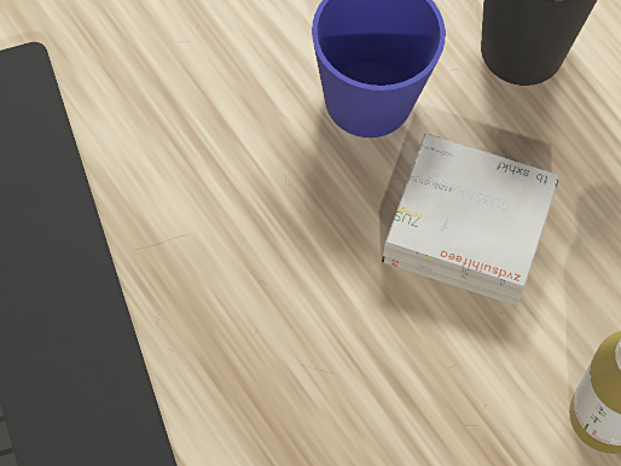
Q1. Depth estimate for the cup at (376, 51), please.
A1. Approximately 1.075 metres

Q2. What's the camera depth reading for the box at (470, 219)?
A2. Approximately 1.016 metres

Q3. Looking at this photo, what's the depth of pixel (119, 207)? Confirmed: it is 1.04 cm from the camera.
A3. It looks closer to 1.04 metres, so I'd double-check that 1.04 cm.

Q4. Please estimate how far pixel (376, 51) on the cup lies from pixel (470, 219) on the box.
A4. Approximately 0.127 metres

